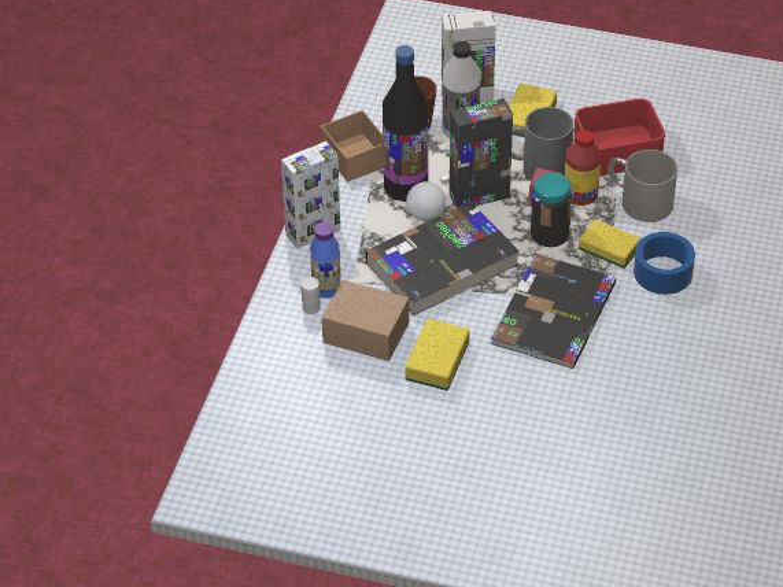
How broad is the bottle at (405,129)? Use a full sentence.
In reality, the bottle at (405,129) is 0.07 m wide.
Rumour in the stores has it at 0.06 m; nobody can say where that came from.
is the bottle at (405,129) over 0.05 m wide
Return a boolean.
true
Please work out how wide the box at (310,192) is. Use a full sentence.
The physical width of the box at (310,192) comes out to 0.09 m.
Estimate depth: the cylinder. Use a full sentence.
The distance between the lens and the cylinder is 3.56 m.
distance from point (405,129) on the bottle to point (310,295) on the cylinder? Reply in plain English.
Straight-line distance, point (405,129) on the bottle to point (310,295) on the cylinder: 0.32 m.
